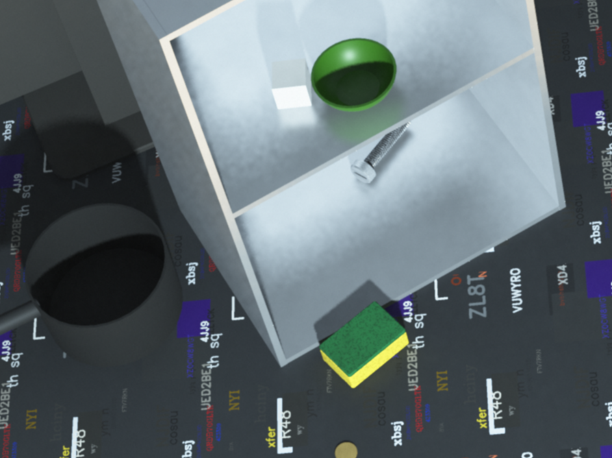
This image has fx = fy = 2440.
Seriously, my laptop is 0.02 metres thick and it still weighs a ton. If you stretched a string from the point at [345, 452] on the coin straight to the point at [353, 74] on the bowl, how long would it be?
My estimate is 0.43 metres.
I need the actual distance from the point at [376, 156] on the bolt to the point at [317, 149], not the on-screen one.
That's roughly 0.35 metres.
